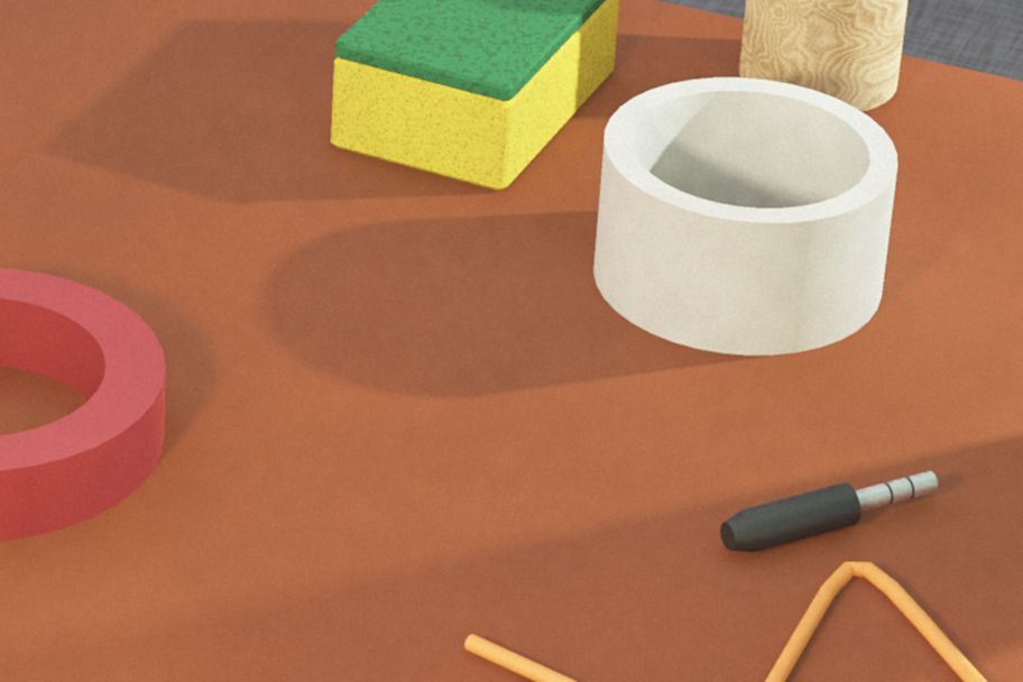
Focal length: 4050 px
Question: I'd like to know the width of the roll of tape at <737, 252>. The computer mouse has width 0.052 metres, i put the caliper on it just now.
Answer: Approx. 0.091 metres.

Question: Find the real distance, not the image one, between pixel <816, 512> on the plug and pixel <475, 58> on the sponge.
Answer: Approx. 0.237 metres.

